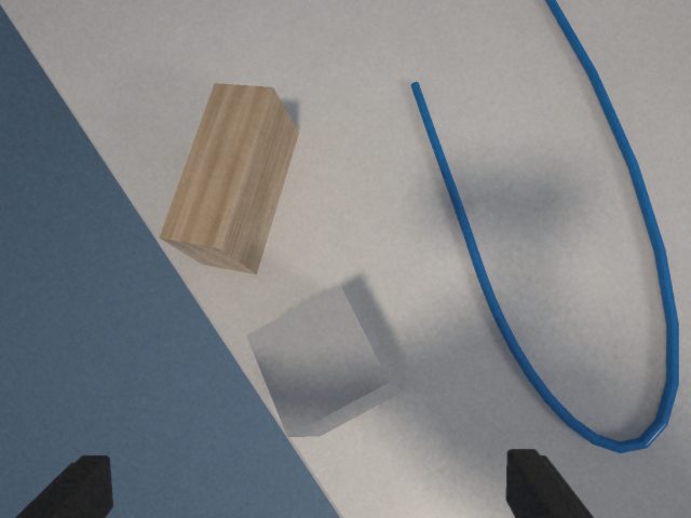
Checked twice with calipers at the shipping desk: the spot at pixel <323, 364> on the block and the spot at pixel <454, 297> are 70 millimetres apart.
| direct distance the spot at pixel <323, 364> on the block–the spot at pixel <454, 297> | 70 millimetres |
